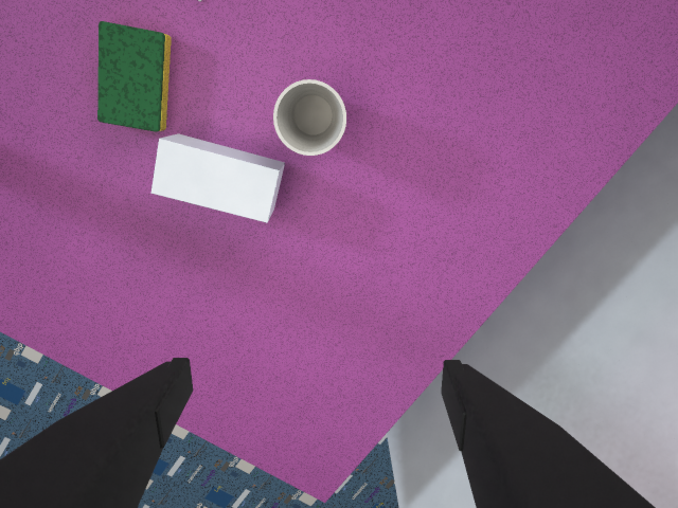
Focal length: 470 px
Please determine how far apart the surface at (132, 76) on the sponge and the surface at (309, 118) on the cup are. 177 millimeters
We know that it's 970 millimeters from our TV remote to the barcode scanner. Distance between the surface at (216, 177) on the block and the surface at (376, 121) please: 178 millimeters
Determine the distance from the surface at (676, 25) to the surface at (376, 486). 1639 millimeters
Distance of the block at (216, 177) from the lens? 454 millimeters
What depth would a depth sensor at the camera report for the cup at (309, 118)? 492 millimeters
